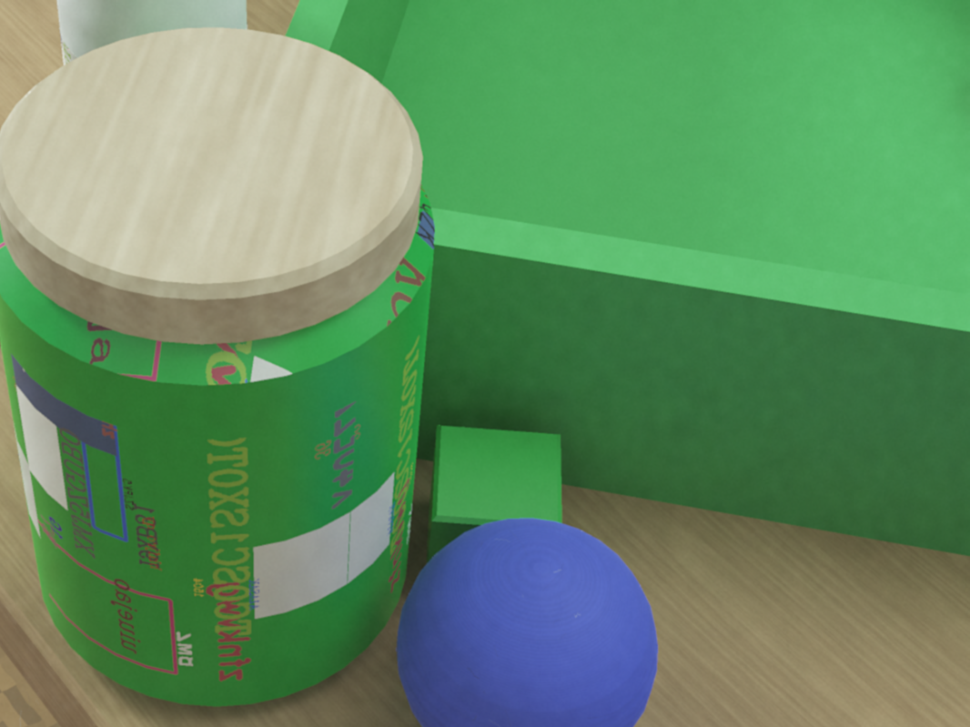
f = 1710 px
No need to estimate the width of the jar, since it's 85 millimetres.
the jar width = 85 millimetres.
